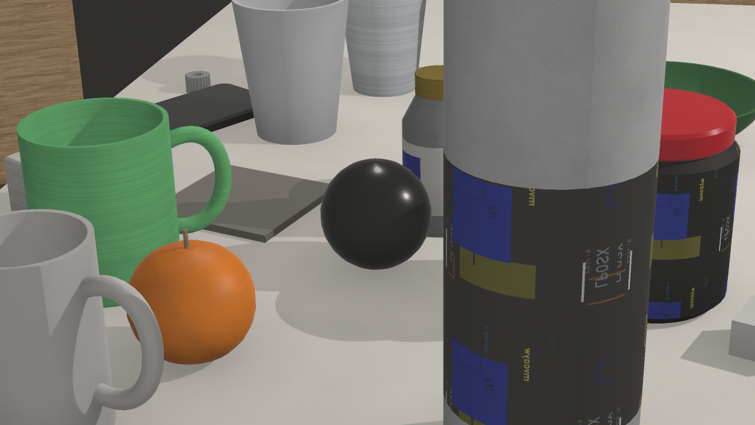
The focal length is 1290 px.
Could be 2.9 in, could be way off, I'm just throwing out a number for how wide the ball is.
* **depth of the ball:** 29.2 in.
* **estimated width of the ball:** 2.6 in.
